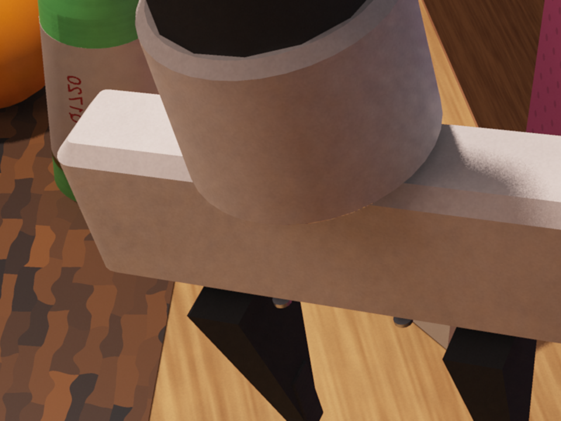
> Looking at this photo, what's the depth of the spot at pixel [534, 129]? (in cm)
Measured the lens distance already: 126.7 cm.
126.7
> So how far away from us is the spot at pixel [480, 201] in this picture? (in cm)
37.1
